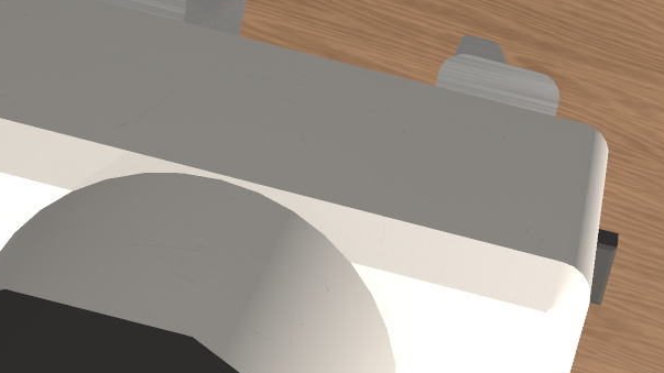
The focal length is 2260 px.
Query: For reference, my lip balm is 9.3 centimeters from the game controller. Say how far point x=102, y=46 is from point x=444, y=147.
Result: Estimated: 4.4 centimeters.
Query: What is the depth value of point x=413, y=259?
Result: Approximately 24.5 centimeters.
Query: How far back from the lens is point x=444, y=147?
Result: 27 centimeters or so.
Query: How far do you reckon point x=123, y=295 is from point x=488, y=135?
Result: About 7.9 centimeters apart.
